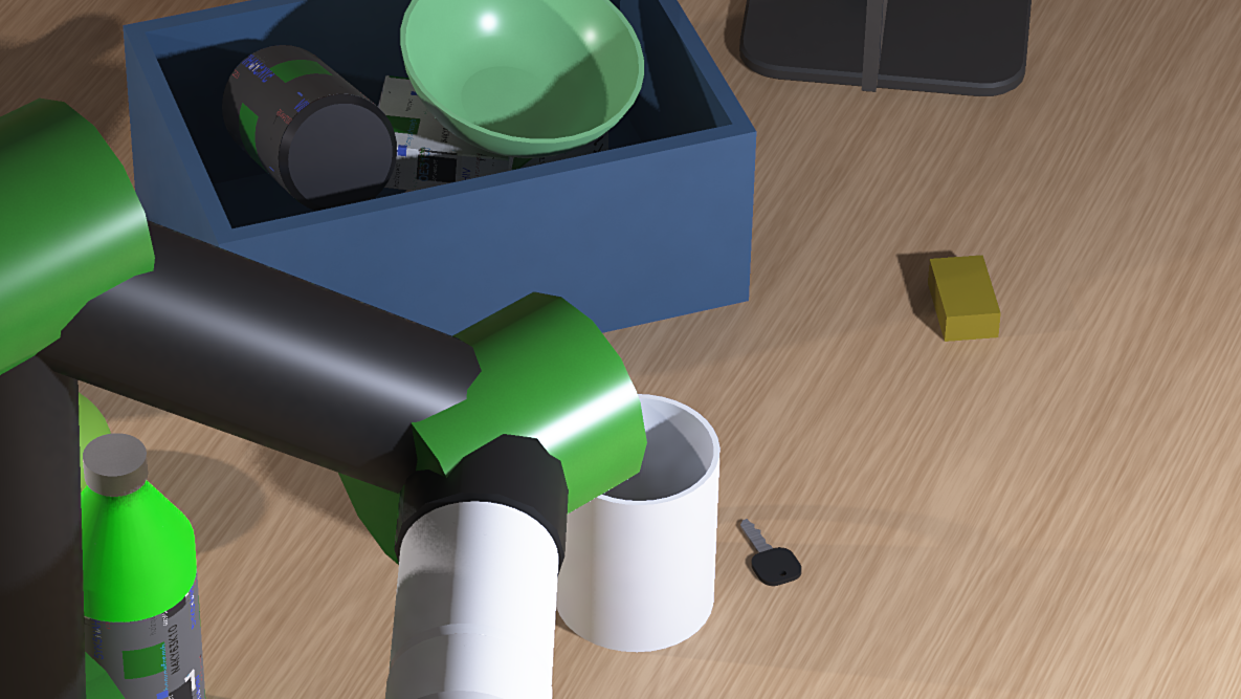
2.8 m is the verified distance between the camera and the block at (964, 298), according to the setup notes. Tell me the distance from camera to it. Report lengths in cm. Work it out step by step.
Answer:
Distance ≈ 280.0 cm (from the question)
No estimate is needed, so the answer is 280.0 cm.
